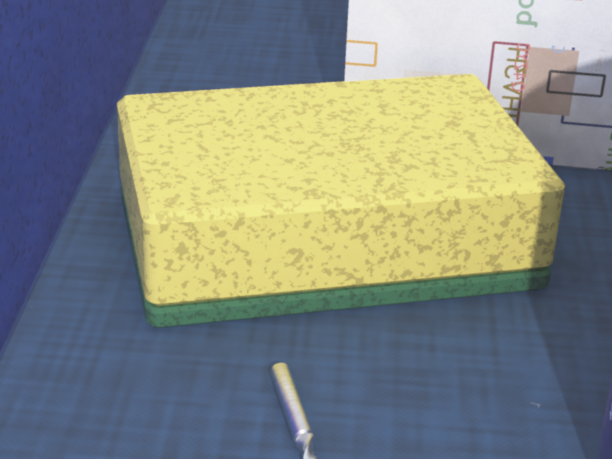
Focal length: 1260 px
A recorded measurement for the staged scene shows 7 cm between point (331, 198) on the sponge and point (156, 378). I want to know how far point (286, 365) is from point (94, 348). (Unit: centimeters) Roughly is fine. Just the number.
6
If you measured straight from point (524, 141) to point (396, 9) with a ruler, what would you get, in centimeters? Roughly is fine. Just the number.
8
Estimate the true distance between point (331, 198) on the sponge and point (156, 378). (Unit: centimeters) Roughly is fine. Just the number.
7
